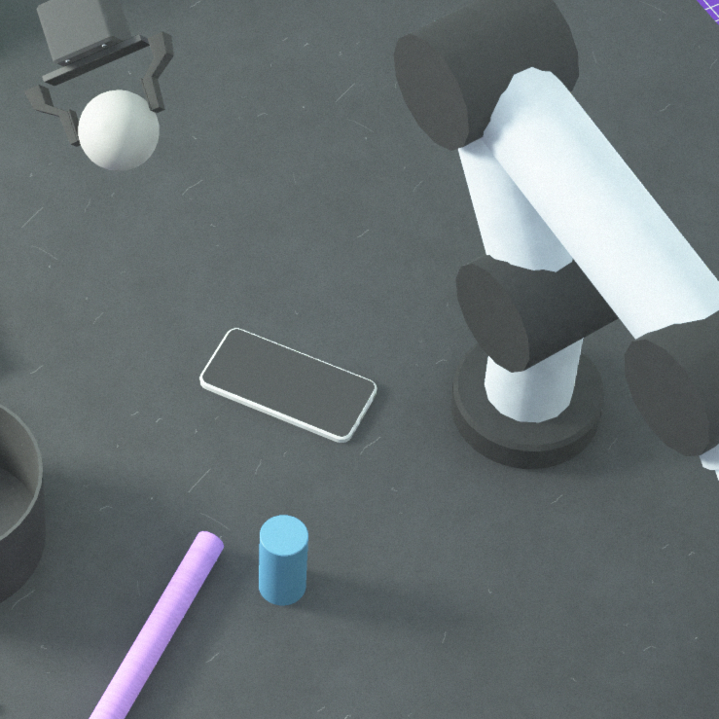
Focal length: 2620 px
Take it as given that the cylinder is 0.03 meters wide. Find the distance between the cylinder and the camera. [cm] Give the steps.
Real size ≈ 3.0 cm (given)
Opposite edges: (259, 559), (306, 561)
Size in the image = √((306 − 259)² + (561 − 559)²) = 47 px
Distance from the camera = focal length × real size / size in the image = 2620 × 3.0 / 47 = 167.2 cm
